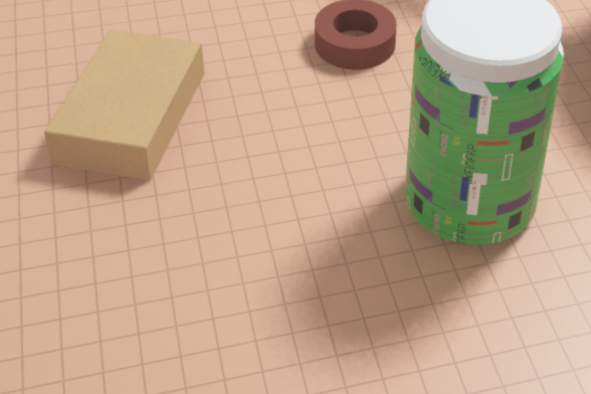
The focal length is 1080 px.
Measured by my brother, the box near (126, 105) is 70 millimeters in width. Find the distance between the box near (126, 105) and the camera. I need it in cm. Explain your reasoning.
True size ≈ 7.0 cm (as stated)
Edge pixels: (78, 79), (176, 128)
Size in pixels = √((176 - 78)² + (128 - 79)²) = 110 px
Distance = focal length × true size / size in pixels = 1080 × 7.0 / 110 = 68.7 cm
